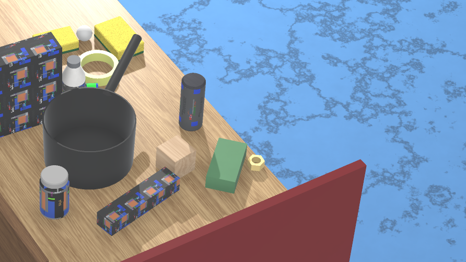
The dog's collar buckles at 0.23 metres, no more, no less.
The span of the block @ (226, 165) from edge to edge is 0.07 metres.
